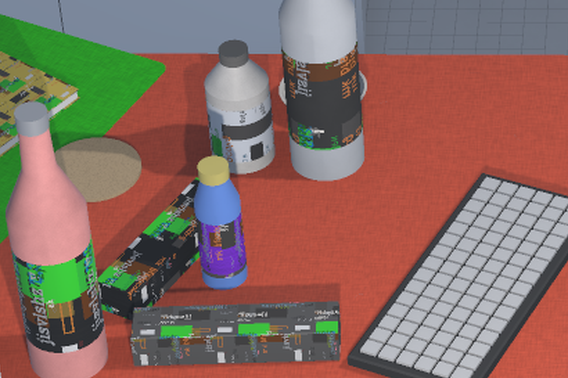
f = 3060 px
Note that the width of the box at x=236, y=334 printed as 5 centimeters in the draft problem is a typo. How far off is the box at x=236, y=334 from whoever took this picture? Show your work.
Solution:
Physical span ≈ 5.5 cm
Edge pixels: (234, 305), (236, 362)
Apparent span = √((236 − 234)² + (362 − 305)²) = 57 px
Distance from the camera = focal length × physical span ÷ apparent span = 3060 × 5.5 ÷ 57 = 295.3 cm
